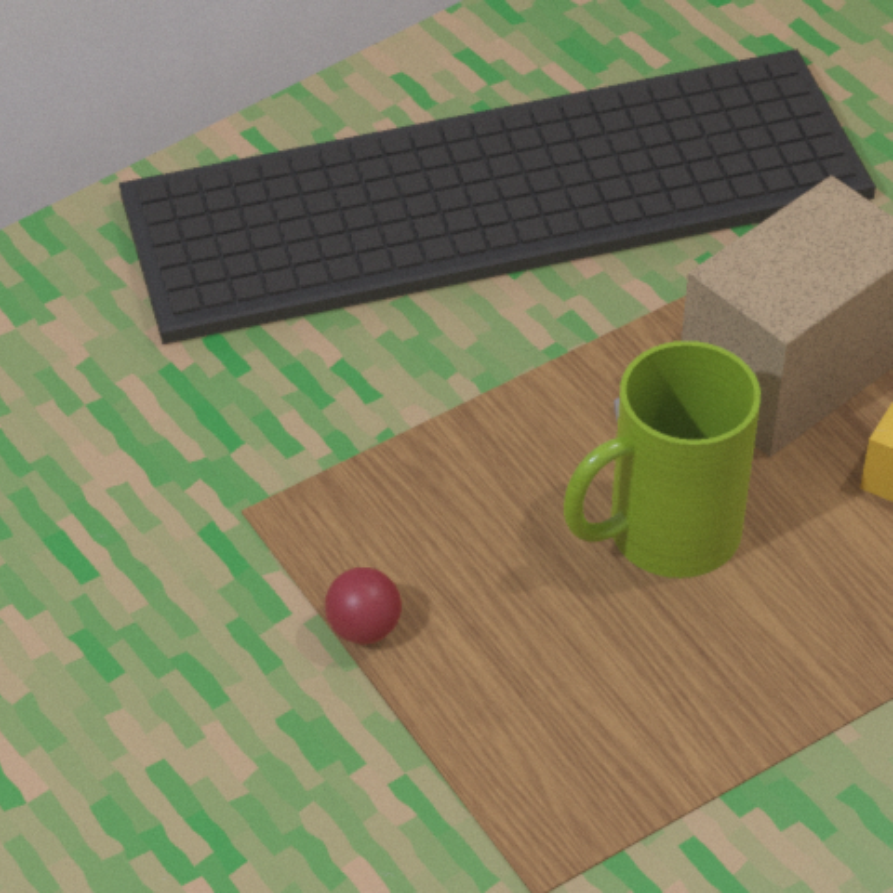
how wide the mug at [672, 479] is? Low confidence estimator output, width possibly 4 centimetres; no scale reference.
8 centimetres
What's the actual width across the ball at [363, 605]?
4 centimetres
